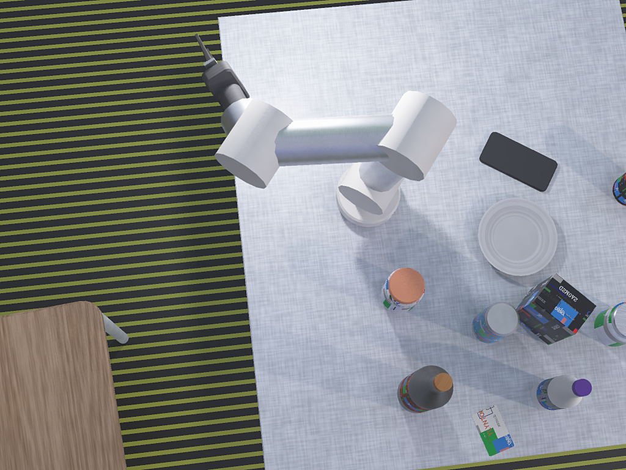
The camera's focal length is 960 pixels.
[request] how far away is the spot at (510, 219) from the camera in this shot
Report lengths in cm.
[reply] 196
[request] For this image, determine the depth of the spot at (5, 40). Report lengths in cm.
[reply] 267
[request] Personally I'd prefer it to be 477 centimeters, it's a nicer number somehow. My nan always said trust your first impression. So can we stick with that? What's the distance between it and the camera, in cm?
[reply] 267
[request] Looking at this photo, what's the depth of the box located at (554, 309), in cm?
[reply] 175
